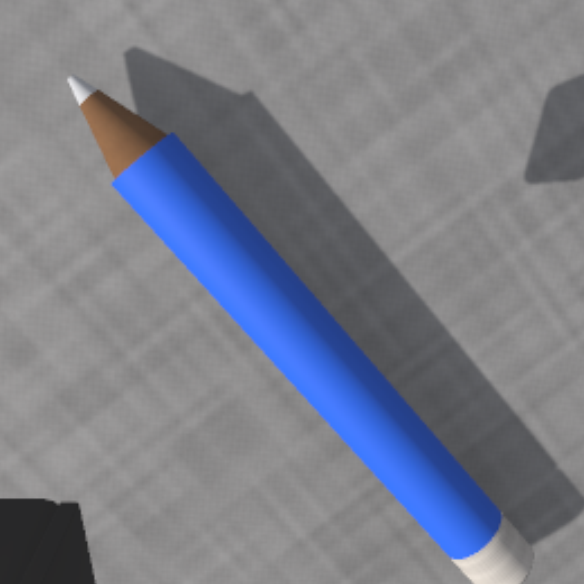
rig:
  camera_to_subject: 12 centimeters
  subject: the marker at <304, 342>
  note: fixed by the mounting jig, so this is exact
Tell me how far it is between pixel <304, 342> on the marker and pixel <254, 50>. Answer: 4 centimeters
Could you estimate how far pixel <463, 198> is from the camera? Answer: 13 centimeters from the camera.
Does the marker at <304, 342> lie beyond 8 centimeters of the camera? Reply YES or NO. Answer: YES
